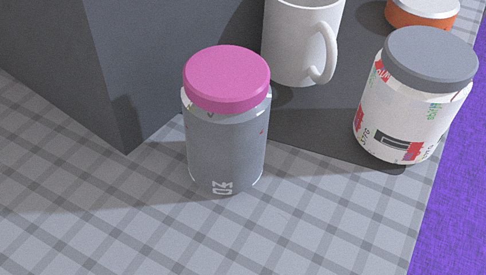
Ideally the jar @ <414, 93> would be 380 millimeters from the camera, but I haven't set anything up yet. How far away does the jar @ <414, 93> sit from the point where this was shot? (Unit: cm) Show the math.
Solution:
Actual span ≈ 12.0 cm
Edges: (374, 154), (448, 31)
Span in the image = √((448 − 374)² + (154 − 31)²) = 144 px
Focal length ≈ 410 px
Distance from the camera = focal length × actual span ÷ span in the image = 410 × 12.0 ÷ 144 = 34.2 cm
